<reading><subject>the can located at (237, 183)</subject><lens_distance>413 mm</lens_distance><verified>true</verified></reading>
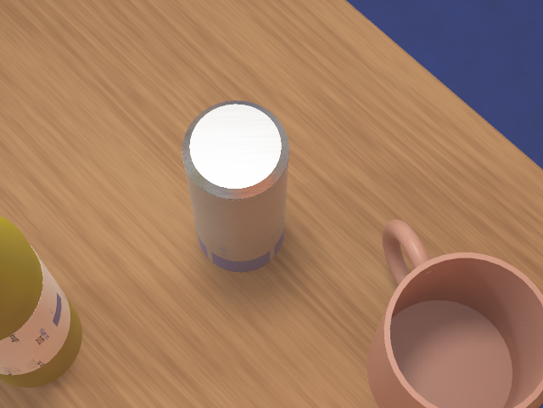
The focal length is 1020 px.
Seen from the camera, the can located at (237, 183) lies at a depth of 413 mm.
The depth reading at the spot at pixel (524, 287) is 443 mm.
